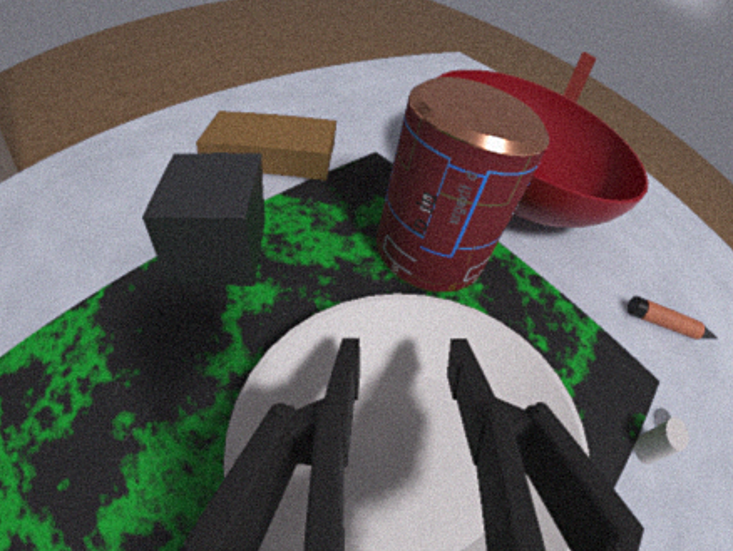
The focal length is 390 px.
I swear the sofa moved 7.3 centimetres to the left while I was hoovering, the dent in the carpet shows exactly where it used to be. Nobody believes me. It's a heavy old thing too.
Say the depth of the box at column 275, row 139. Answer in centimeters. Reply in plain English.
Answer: The distance from the camera to the box at column 275, row 139 is 27.3 centimetres.
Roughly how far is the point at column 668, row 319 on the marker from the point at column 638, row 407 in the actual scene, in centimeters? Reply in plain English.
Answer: The direct distance between the point at column 668, row 319 on the marker and the point at column 638, row 407 works out to 8.8 centimetres.
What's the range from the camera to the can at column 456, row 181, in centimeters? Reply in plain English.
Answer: The depth of the can at column 456, row 181 is 16.9 centimetres.
